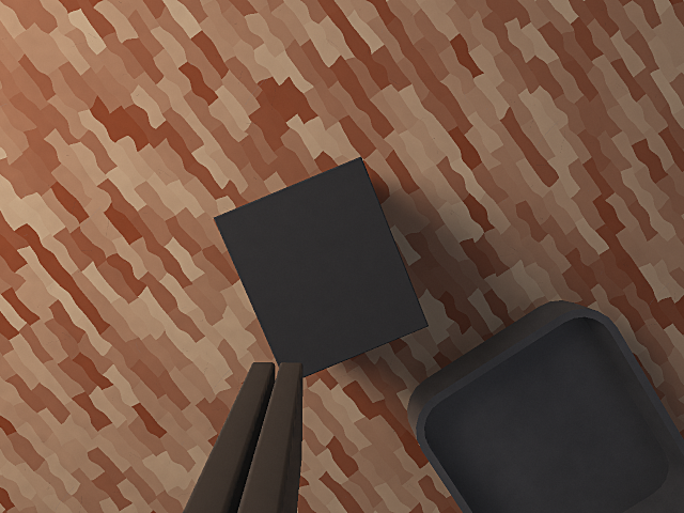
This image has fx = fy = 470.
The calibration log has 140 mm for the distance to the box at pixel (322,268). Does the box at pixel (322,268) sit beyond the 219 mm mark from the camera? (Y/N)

N.

